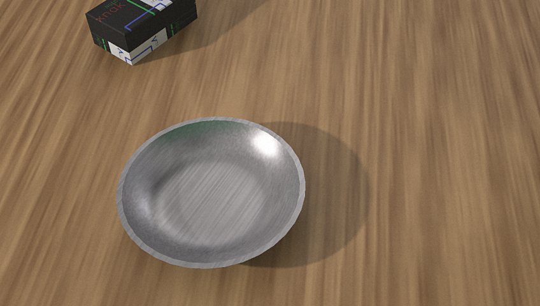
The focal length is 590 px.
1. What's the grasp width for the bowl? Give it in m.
0.099 metres.
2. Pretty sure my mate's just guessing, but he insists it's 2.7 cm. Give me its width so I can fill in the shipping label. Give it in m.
0.099 metres.
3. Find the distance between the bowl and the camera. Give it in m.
0.325 metres.
